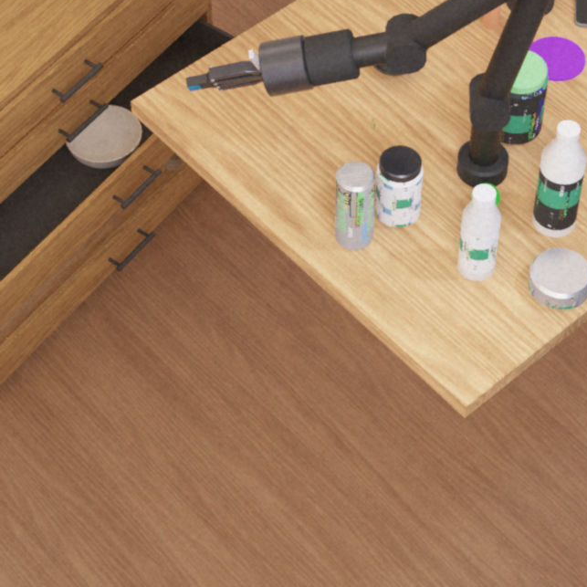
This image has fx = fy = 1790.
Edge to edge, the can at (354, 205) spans 0.05 m.
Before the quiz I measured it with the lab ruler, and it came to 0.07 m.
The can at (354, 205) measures 0.07 m across.
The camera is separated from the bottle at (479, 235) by 3.21 m.
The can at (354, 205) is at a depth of 3.25 m.
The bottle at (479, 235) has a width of 0.07 m.
